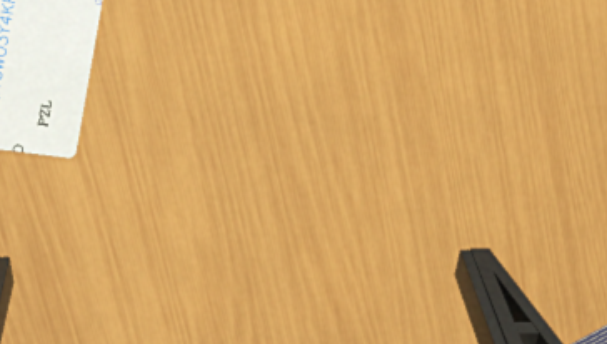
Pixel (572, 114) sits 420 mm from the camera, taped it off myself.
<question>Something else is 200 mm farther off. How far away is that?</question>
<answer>620 mm.</answer>
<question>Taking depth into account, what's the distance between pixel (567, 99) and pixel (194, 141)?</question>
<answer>Around 187 mm.</answer>
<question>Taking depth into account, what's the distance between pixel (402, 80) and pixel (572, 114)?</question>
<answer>Around 98 mm.</answer>
